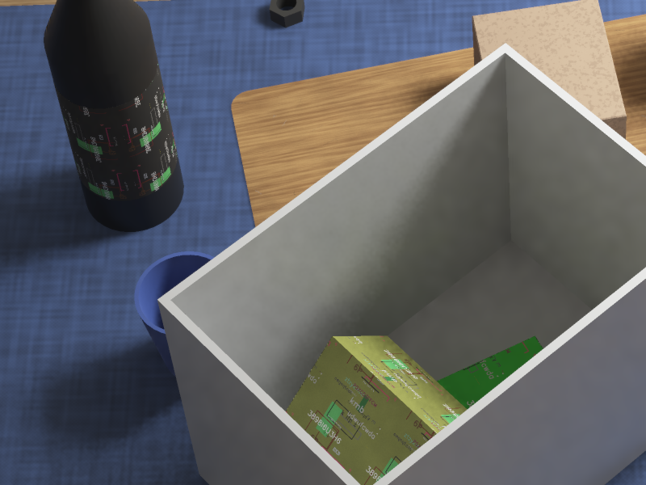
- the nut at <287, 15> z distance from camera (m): 2
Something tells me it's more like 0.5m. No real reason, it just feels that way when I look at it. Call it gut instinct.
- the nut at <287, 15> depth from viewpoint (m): 2
